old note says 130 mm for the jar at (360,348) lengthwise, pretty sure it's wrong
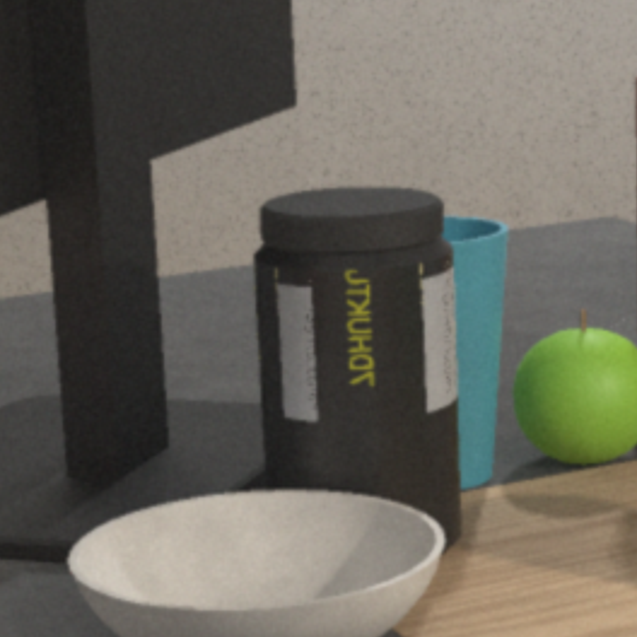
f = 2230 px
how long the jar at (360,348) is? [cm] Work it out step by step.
Distance ≈ 87.3 cm
Edge pixels: (351, 186), (361, 493)
Apparent size = sqrt((361 - 351)^2 + (493 - 186)^2) = 307 px
Actual size = distance * apparent size / focal length = 87.3 * 307 / 2230 = 12.0 cm
